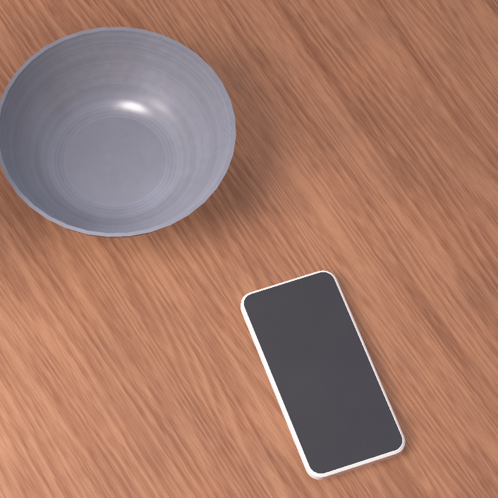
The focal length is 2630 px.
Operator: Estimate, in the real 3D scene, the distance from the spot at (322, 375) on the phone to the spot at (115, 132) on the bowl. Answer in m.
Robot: 0.25 m
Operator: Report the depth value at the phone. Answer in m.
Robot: 1.88 m
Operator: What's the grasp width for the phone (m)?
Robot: 0.07 m
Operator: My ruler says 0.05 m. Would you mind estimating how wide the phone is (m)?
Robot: 0.05 m
